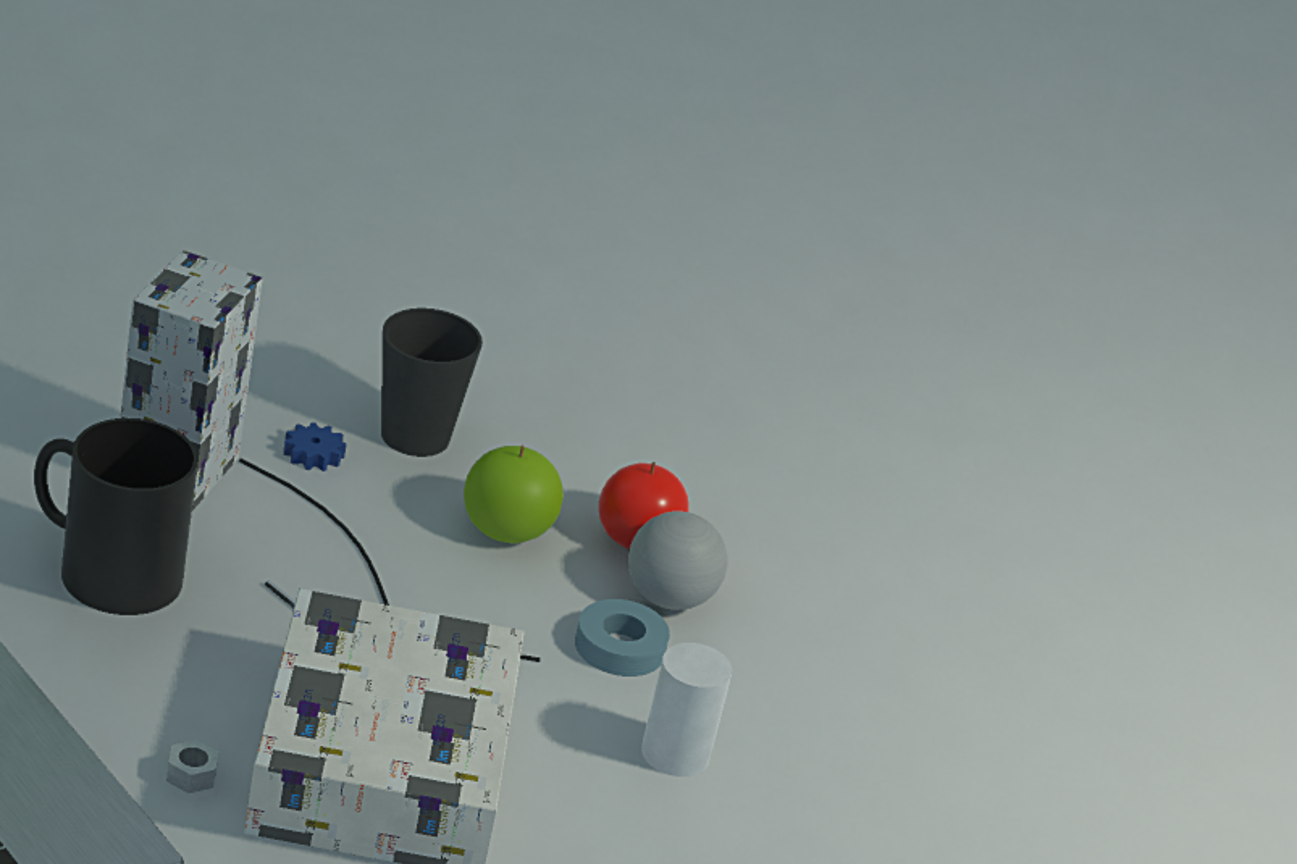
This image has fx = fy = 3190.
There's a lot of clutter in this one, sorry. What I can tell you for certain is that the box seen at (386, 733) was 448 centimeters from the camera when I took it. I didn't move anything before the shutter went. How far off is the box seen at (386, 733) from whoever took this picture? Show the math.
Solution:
Distance ~ 448.0 cm (your figure)
Answer: 448.0 cm
